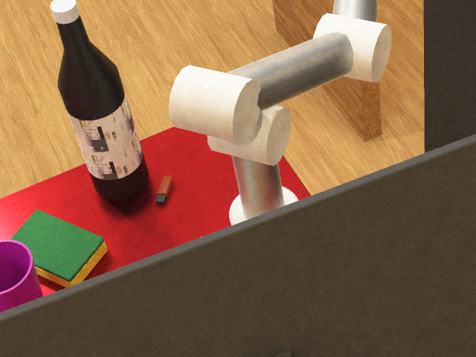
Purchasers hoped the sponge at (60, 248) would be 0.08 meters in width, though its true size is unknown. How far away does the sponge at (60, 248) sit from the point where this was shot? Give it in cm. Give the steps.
Actual size ≈ 7.7 cm
Edges: (43, 277), (68, 223)
Size in the image = √((68 − 43)² + (277 − 223)²) = 60 px
Focal length ≈ 1040 px
Depth = focal length × actual size / size in the image = 1040 × 7.7 / 60 = 133.5 cm
